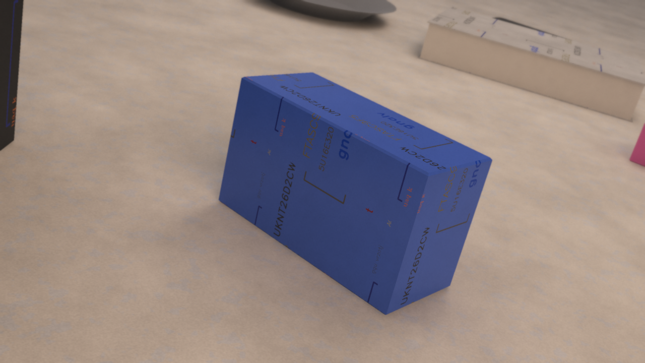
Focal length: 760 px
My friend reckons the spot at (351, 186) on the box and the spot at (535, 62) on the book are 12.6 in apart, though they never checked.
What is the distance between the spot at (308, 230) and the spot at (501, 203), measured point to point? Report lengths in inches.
5.6
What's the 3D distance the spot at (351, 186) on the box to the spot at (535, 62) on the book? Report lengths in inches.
16.1
